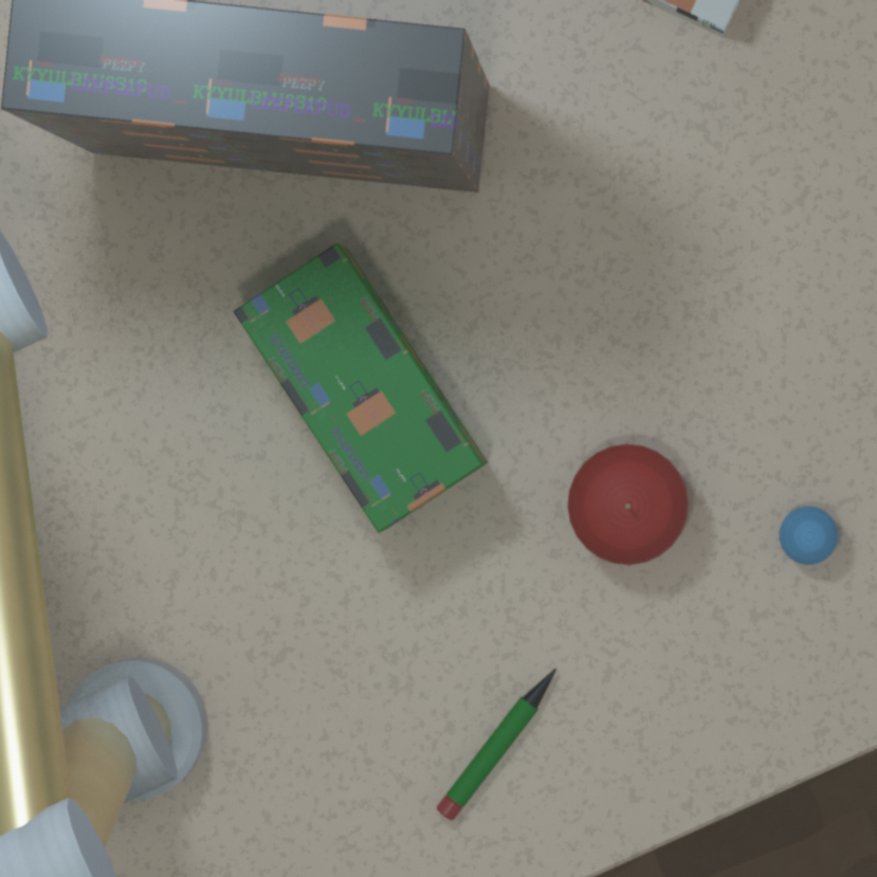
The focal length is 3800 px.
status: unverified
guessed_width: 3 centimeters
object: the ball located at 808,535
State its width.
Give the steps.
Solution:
Distance from the camera ~ 191.9 cm
Opposite edges: (779, 535), (837, 535)
Span in the image = 837 - 779 = 58 px
Real span = distance from the camera * span in the image / focal length = 191.9 * 58 / 3800 = 2.9 cm
